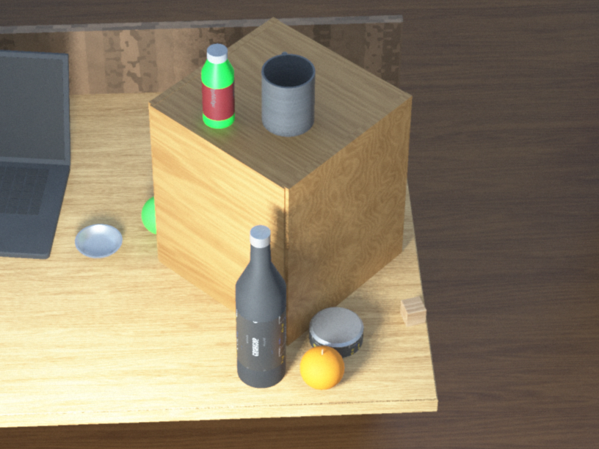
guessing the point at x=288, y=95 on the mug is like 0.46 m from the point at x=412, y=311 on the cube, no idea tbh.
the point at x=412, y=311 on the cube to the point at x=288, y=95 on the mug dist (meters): 0.44
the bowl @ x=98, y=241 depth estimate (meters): 3.17
